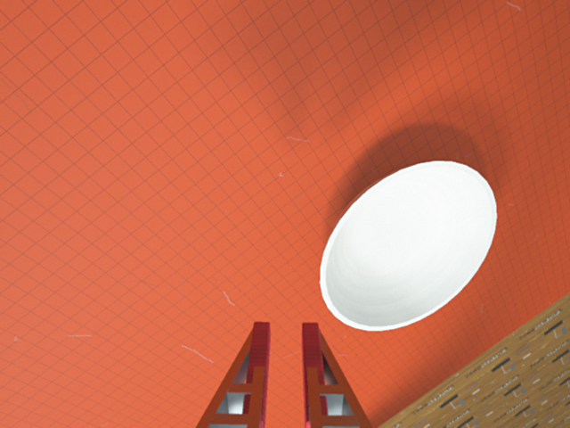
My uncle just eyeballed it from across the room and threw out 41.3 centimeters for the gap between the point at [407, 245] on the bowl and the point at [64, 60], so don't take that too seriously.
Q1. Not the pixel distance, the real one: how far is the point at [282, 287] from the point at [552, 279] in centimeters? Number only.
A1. 25.3

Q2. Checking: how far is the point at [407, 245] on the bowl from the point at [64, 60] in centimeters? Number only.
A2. 21.1

